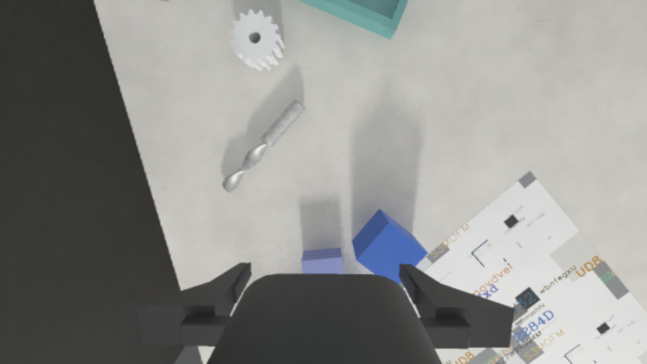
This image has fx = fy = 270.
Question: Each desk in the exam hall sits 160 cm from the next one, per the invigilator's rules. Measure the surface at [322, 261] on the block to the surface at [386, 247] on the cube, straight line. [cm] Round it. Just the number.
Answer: 5

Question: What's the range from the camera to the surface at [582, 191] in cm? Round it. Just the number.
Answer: 21

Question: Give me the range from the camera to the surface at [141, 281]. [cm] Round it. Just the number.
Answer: 63

